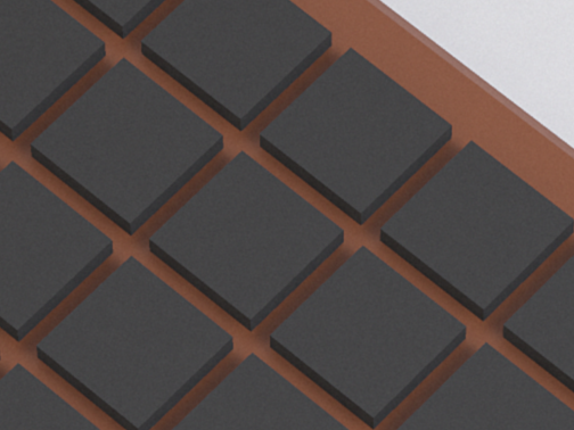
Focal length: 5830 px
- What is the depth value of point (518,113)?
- Approximately 68.9cm
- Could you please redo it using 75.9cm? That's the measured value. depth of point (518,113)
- 75.9cm
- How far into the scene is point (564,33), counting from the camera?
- Approximately 78.2cm
